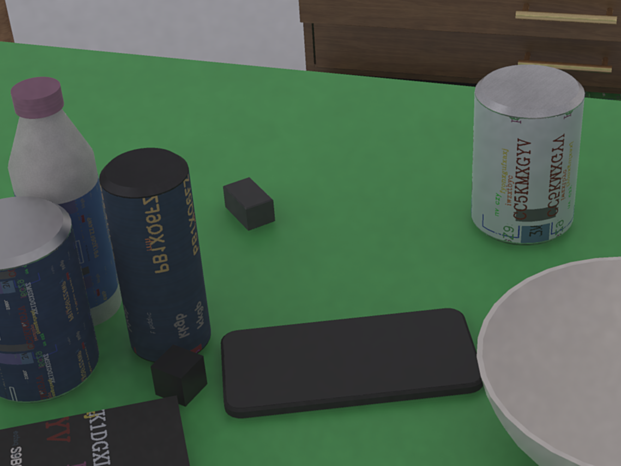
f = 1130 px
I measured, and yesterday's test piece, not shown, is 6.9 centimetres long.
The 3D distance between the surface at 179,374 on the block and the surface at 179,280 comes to 5.7 centimetres.
